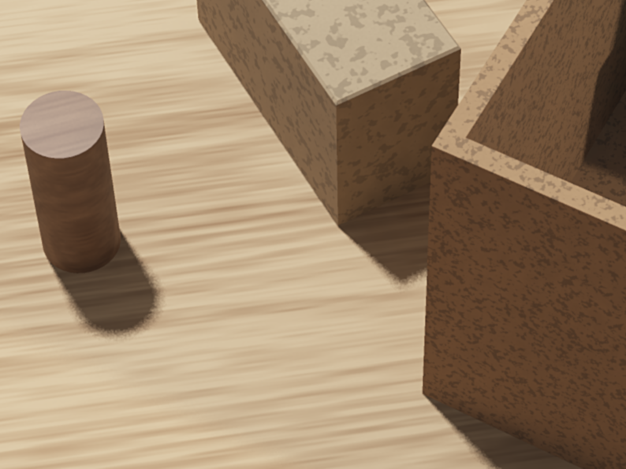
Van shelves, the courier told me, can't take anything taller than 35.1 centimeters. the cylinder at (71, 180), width 2.2 centimeters.
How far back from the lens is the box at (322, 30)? 68.7 centimeters.
